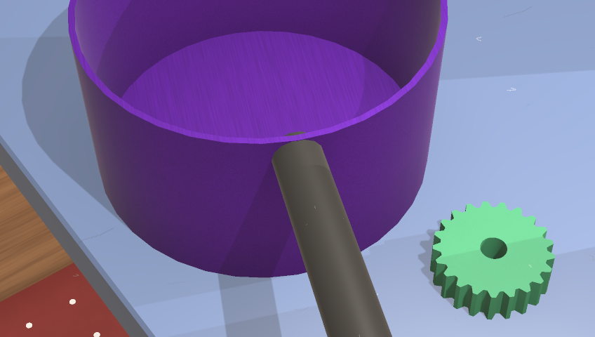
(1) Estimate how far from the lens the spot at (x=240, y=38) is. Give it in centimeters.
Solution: Maybe 70.7 cm.
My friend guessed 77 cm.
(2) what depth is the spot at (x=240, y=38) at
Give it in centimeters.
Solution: That's 70.7 cm.
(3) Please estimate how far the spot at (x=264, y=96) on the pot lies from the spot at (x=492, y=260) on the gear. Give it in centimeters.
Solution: My estimate is 15.6 cm.
